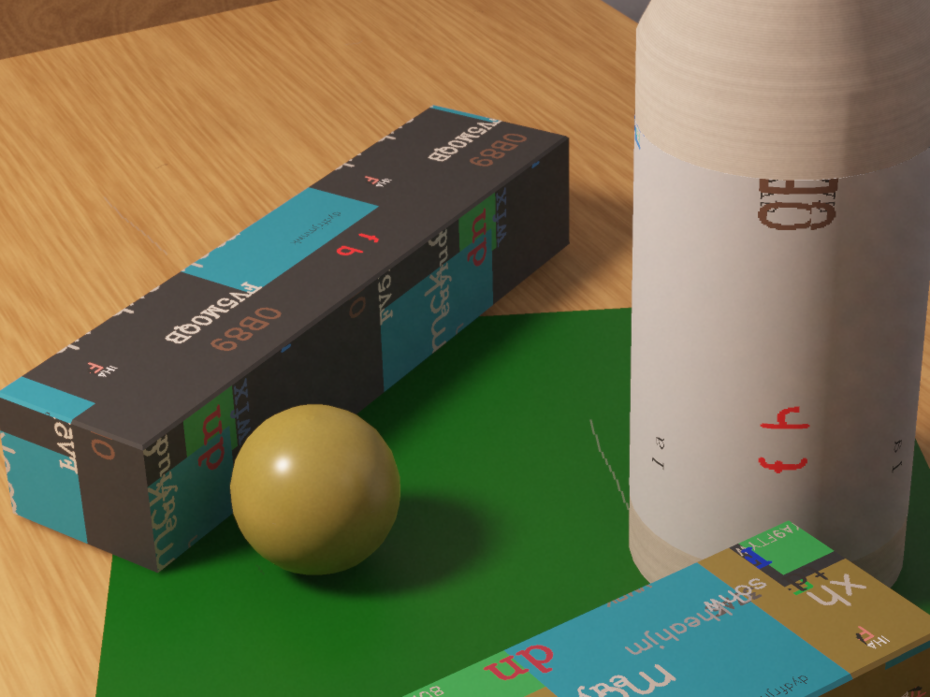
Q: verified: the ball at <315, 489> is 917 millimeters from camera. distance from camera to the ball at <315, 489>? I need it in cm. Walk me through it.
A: Distance ≈ 91.7 cm (from the question)
There's nothing to calculate: the depth is 91.7 cm.
